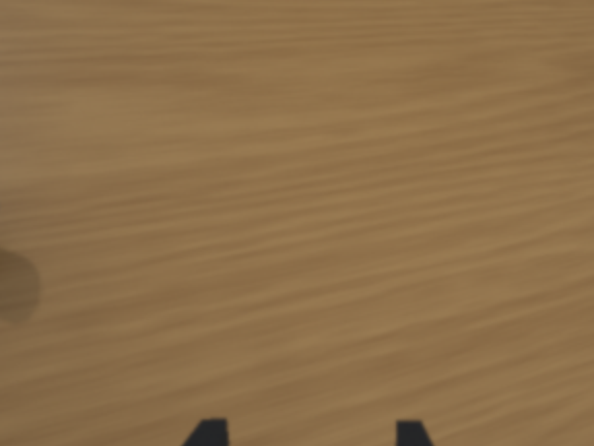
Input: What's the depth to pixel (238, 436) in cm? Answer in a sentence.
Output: I'd estimate 18.4 cm.
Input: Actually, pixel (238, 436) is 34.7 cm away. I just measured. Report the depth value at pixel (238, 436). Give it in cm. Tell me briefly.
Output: 34.7 cm, going by the figure you gave.
